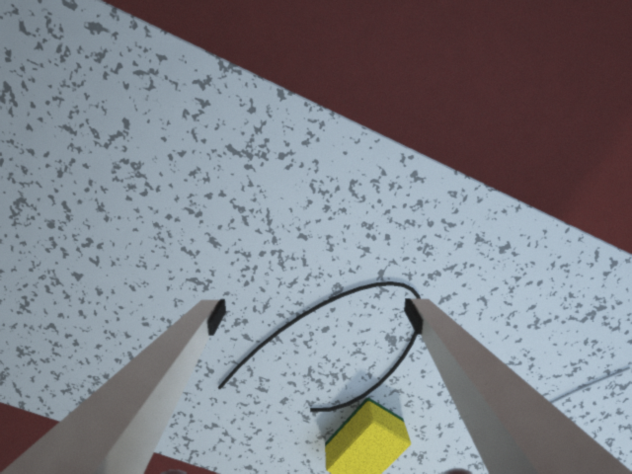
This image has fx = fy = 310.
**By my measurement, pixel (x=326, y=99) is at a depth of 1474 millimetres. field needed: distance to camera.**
1474 millimetres

